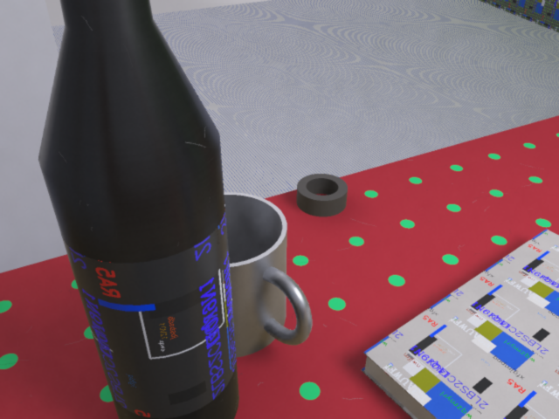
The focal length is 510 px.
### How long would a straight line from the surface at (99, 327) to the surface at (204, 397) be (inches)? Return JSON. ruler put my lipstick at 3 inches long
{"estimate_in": 2.9}

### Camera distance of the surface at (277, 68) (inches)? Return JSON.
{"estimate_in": 130.2}

